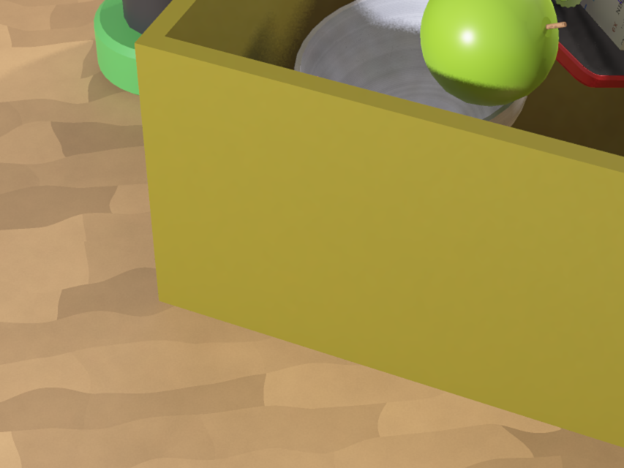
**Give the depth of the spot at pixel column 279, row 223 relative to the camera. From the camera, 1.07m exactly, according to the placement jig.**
1.07m

